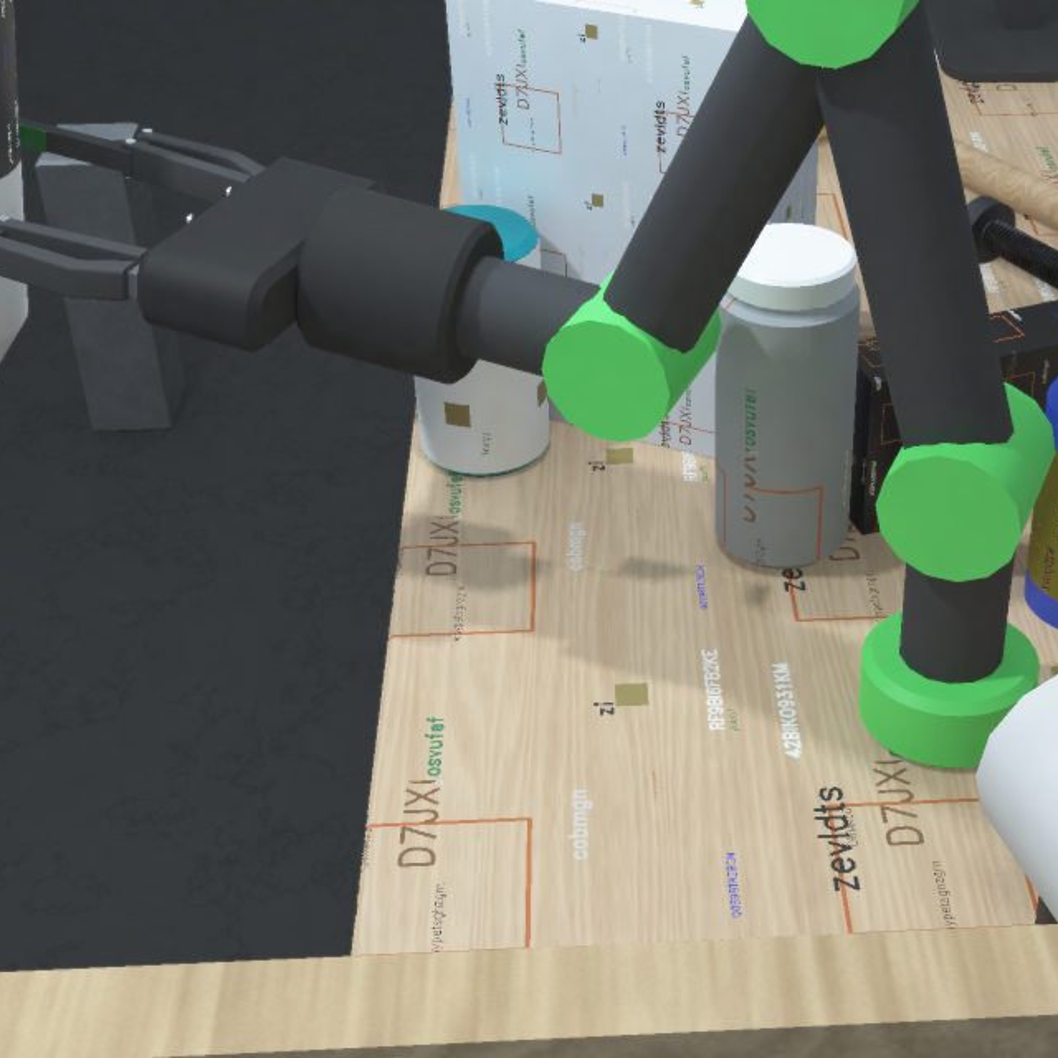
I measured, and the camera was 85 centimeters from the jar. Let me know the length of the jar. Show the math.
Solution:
Distance from the camera ≈ 85.0 cm (your figure)
Edge pixels: (775, 568), (793, 223)
Size in pixels = √((793 − 775)² + (568 − 223)²) = 345 px
Focal length ≈ 1890 px
Physical size = distance from the camera × size in pixels / focal length = 85.0 × 345 / 1890 = 15.5 cm
